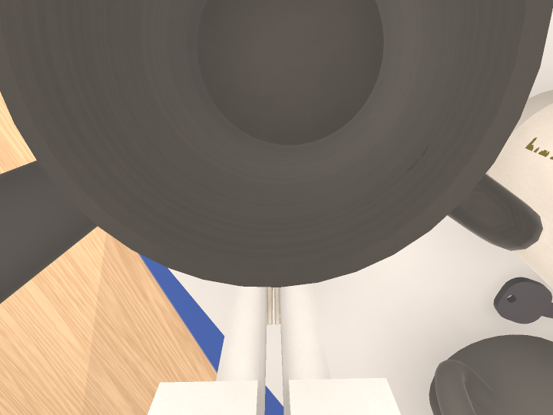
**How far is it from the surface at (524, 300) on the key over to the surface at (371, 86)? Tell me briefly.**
It comes to 11.4 centimetres.

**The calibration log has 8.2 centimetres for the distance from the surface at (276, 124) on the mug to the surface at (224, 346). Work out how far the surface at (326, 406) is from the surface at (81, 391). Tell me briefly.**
It comes to 130.6 centimetres.

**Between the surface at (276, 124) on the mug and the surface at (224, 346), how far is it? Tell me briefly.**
Straight line: 8.2 centimetres.

